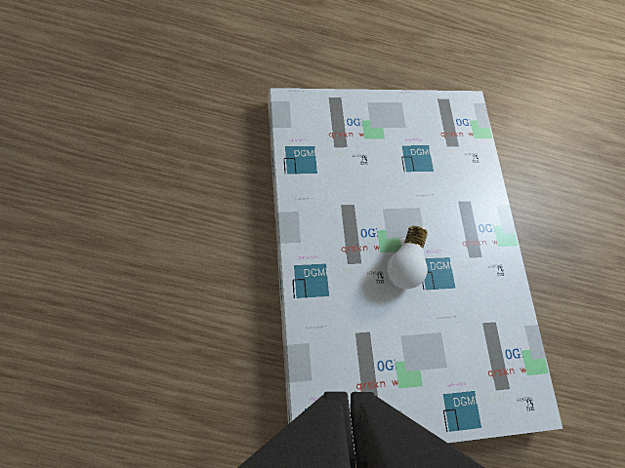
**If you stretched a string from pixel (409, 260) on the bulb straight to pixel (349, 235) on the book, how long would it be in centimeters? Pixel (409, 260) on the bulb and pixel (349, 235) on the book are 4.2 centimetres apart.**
4.2

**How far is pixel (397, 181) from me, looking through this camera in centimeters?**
27.7

